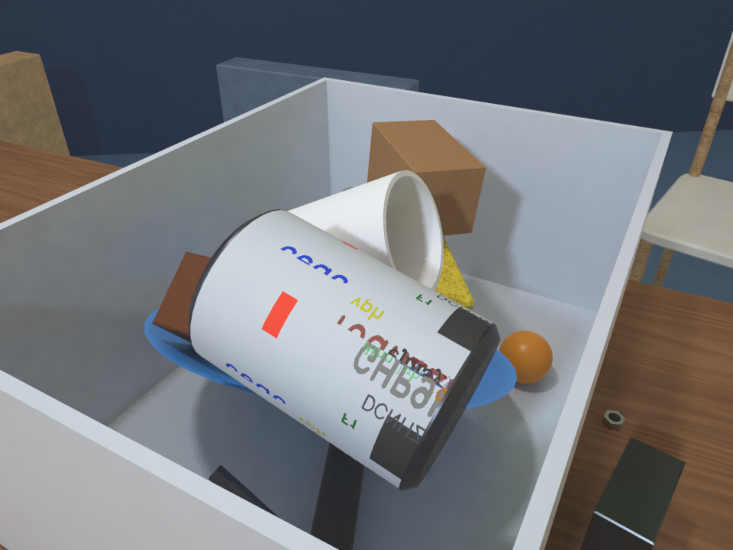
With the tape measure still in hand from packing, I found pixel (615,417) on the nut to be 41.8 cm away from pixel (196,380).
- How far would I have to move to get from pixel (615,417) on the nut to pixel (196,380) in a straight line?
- 41.8 cm
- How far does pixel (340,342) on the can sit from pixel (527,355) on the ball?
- 33.9 cm
